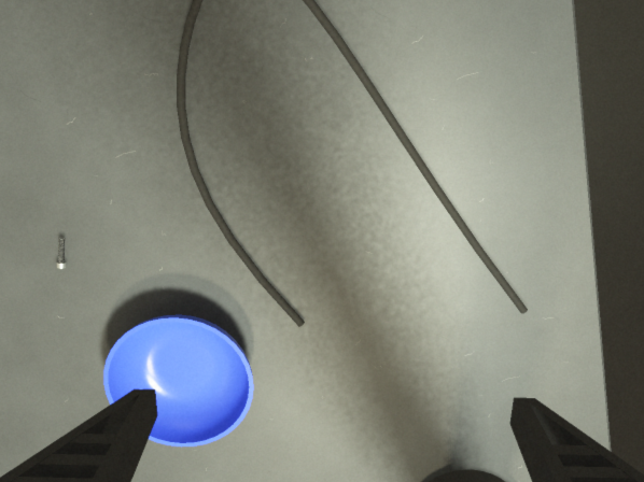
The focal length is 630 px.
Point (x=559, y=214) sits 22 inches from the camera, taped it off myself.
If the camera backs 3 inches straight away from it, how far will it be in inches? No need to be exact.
25 inches
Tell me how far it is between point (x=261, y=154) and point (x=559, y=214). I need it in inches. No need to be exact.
About 11 inches
